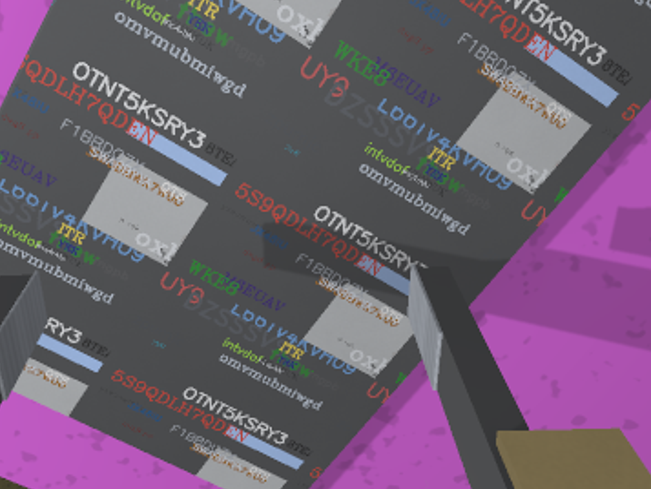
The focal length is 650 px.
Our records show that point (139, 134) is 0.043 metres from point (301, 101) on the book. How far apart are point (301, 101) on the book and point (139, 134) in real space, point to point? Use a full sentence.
The segment joining point (301, 101) on the book and point (139, 134) has a length of 0.043 metres.
